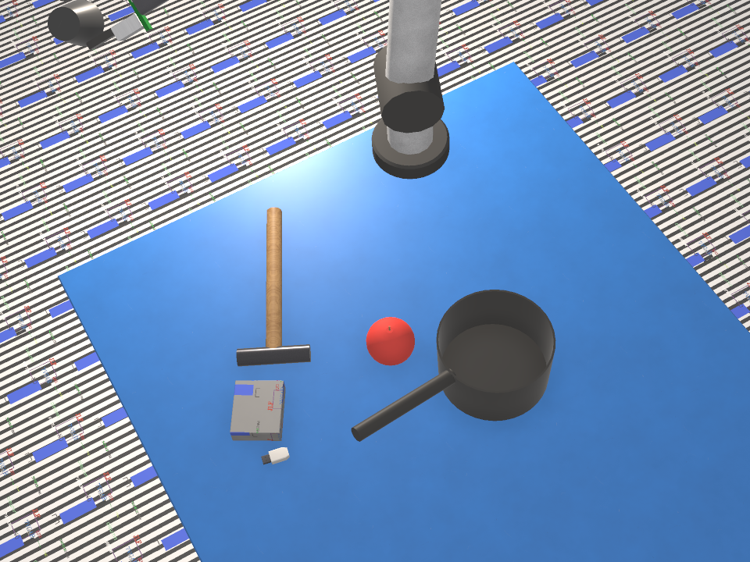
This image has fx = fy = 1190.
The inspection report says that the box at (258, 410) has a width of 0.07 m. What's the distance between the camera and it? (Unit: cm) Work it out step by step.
True size = 7.0 cm (from the question)
Opposite edges: (233, 408), (283, 412)
Size in the image = sqrt((283 - 233)**2 + (412 - 408)**2) = 50 px
Depth = focal length * true size / size in the image = 1190 * 7.0 / 50 = 166.6 cm
